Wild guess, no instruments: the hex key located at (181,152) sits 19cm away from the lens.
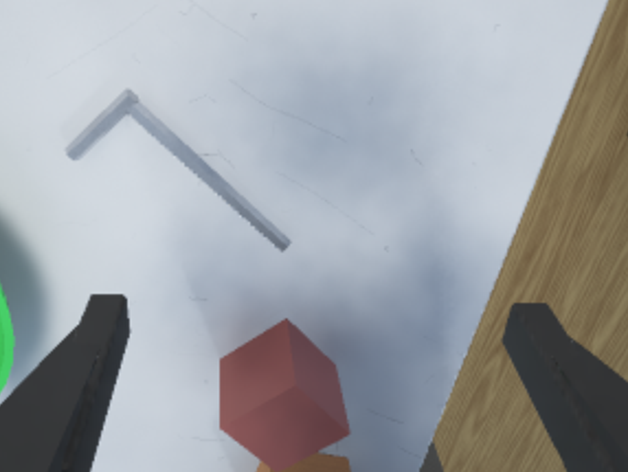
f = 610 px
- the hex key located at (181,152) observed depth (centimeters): 18.4
